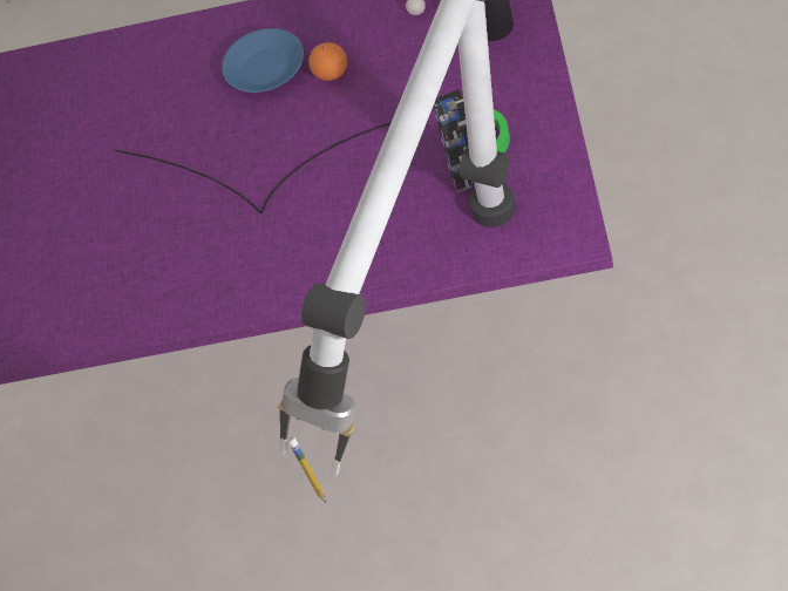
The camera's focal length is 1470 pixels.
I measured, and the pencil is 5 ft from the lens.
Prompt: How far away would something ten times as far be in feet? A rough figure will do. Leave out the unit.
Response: 50

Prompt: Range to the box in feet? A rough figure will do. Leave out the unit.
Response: 6

